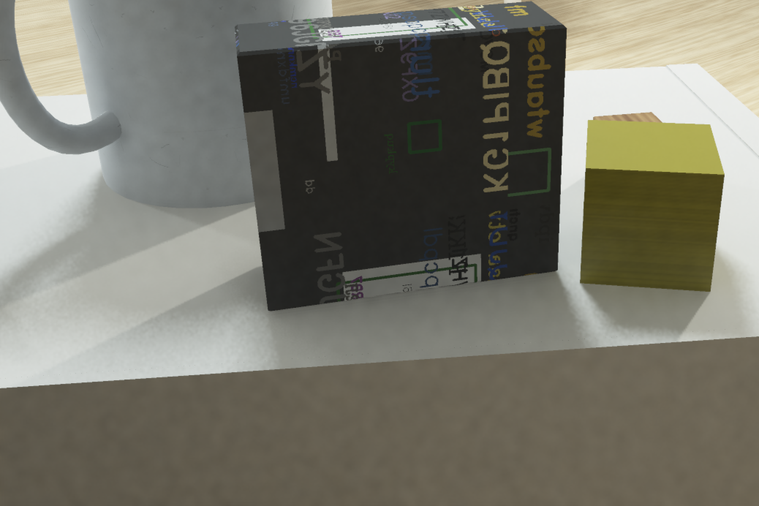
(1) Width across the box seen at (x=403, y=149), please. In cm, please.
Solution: ~8.5cm
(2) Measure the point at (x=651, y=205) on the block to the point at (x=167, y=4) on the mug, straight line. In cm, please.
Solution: ~16cm
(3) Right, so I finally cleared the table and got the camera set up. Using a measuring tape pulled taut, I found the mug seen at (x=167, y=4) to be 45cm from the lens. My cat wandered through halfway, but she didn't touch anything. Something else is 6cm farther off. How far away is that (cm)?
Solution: 51cm
